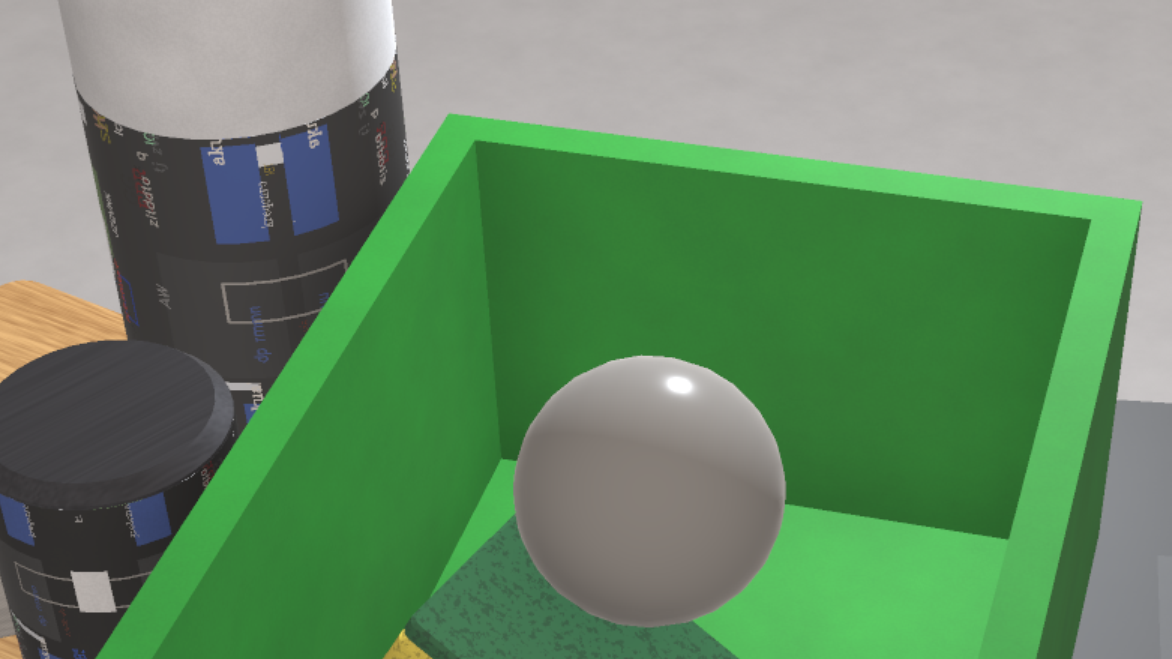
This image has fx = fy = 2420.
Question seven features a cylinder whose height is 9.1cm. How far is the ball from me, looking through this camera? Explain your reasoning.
True size ≈ 6.5 cm
Endpoints: (513, 491), (784, 491)
Size in the image = 784 − 513 = 271 px
Depth = focal length × true size ÷ size in the image = 2420 × 6.5 ÷ 271 = 58.0 cm
